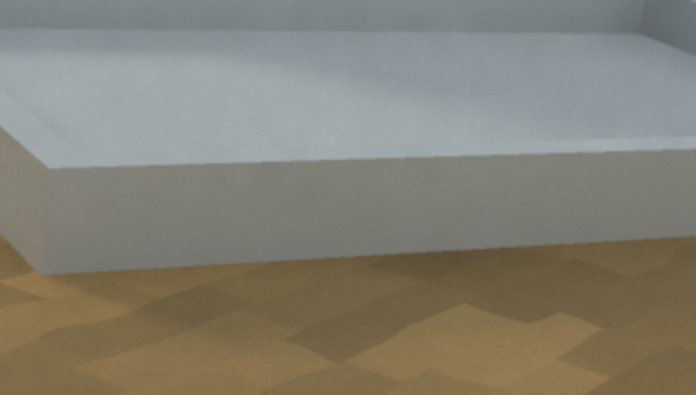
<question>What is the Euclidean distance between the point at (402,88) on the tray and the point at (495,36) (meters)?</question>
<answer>About 0.08 m.</answer>
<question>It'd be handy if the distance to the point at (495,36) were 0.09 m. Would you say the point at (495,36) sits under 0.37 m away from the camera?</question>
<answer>no</answer>
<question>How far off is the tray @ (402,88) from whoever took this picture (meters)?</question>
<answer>Somewhere near 0.43 m.</answer>
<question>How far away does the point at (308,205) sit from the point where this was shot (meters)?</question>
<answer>Around 0.32 m.</answer>
